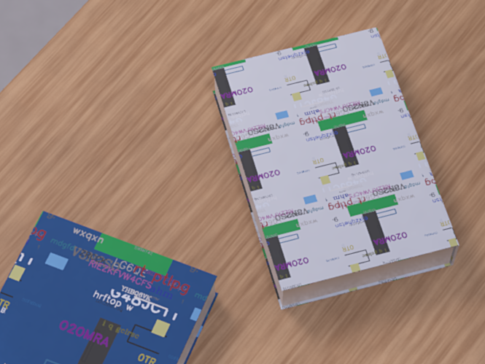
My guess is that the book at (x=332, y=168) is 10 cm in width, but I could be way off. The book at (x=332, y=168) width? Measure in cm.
13 cm
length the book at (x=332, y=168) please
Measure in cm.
19.1 cm
